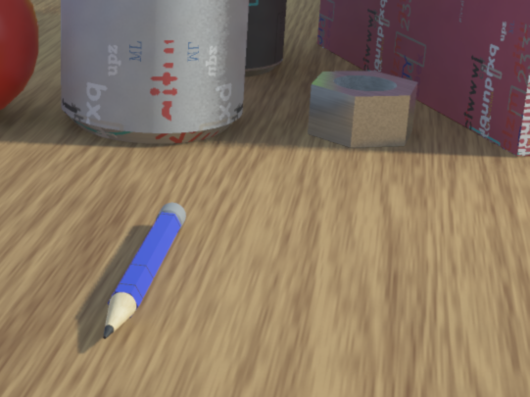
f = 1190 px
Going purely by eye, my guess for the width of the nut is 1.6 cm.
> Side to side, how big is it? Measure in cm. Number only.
4.1
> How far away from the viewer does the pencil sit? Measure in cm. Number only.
31.9
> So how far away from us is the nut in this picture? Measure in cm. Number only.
44.9
